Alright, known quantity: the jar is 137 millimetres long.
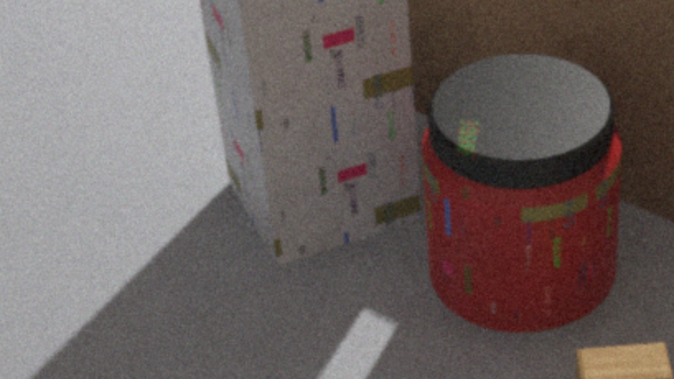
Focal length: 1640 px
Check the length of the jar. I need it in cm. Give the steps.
Real span = 13.7 cm (from the question)
There's nothing to calculate: the length is 13.7 cm.
